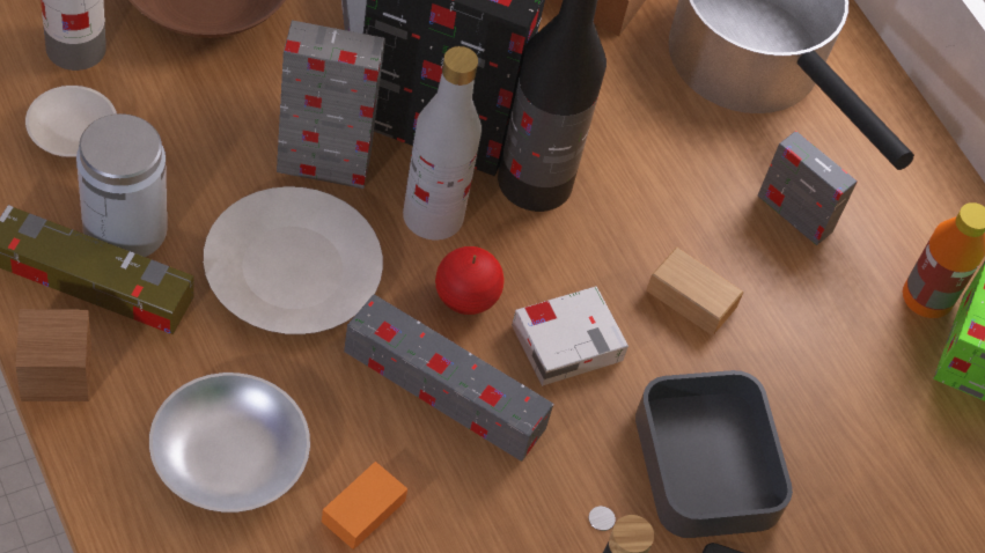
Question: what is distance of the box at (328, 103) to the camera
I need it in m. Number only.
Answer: 1.76

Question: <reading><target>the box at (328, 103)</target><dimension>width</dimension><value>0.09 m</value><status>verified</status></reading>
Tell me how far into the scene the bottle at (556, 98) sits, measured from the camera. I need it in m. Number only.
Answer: 1.75

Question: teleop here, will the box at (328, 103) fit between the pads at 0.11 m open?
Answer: Yes.

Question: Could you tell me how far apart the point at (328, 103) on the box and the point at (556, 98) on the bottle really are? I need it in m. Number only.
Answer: 0.22

